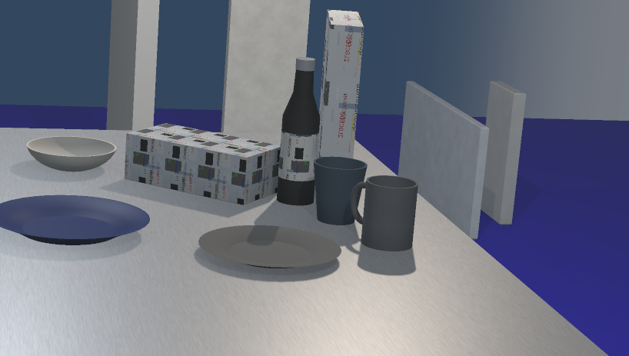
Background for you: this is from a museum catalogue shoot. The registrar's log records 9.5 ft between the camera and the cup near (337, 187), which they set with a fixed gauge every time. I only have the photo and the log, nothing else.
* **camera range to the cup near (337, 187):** 9.5 ft
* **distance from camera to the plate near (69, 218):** 9.2 ft
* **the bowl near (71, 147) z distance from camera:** 10.8 ft
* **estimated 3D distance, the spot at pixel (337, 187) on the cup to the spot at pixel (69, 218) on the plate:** 1.8 ft
